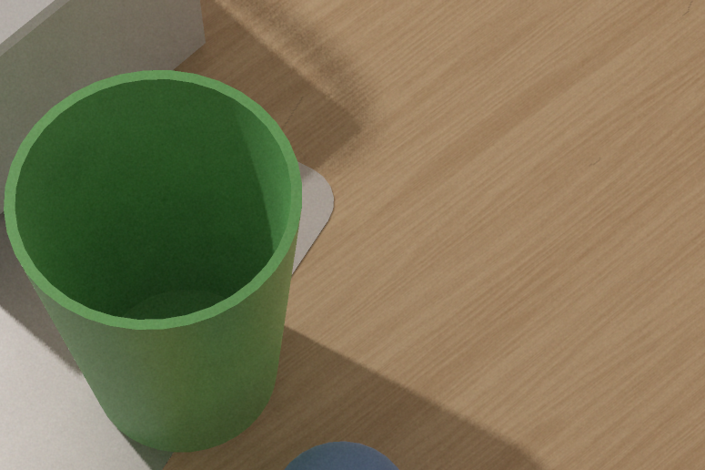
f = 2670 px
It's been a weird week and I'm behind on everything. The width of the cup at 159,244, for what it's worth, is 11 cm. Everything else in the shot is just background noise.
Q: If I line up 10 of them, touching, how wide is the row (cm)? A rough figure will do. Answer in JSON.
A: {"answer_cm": 110}
